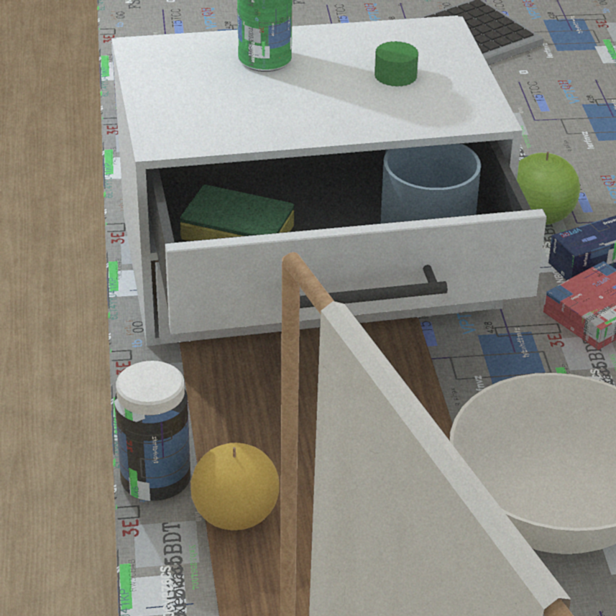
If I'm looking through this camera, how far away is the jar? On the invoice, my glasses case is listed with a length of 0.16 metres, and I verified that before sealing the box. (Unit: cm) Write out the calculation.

True size ≈ 12.5 cm
Opposite edges: (148, 361), (157, 500)
Size in pixels = sqrt((157 - 148)^2 + (500 - 361)^2) = 139 px
Focal length ≈ 1650 px
Depth = focal length * true size / size in pixels = 1650 * 12.5 / 139 = 148.4 cm
